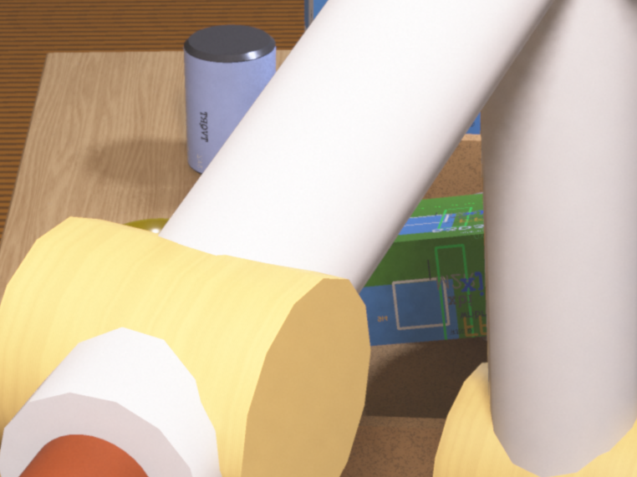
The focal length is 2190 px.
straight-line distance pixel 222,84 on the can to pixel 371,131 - 973 mm
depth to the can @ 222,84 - 1738 mm
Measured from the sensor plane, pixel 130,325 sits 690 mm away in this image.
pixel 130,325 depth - 690 mm
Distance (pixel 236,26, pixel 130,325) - 1034 mm
